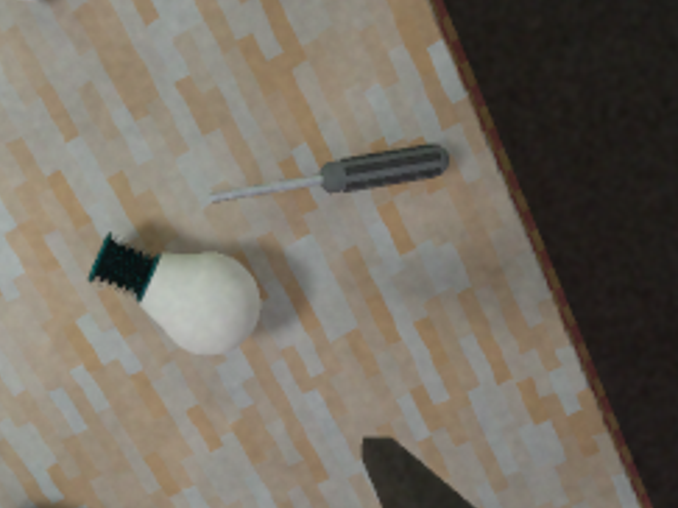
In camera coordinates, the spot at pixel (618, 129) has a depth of 929 millimeters.
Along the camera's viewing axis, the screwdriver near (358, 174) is 300 millimeters out.
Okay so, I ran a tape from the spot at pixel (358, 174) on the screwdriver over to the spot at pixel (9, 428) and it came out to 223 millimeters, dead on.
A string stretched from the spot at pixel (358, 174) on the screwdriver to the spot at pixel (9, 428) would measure 223 millimeters.
